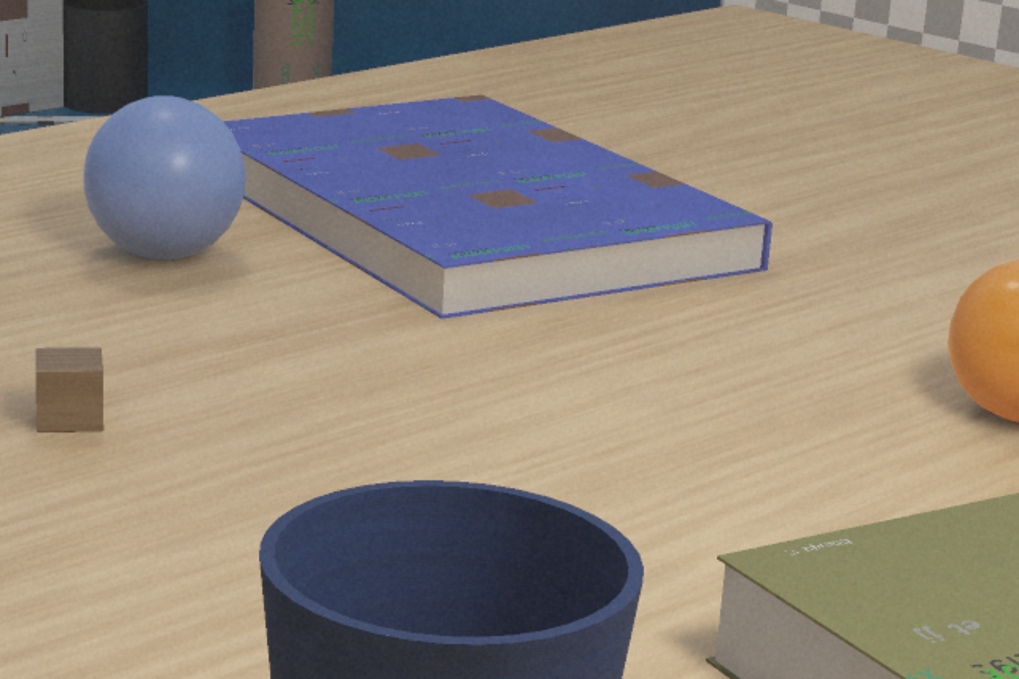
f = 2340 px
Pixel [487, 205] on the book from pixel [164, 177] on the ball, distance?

Approx. 141 mm.

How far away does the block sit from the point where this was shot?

Approx. 786 mm.

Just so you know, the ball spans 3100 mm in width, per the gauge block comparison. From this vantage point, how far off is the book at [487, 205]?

Approx. 976 mm.

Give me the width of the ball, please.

About 65 mm, going by the photo. Is 3100 mm a typo?

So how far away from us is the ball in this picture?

Approx. 928 mm.

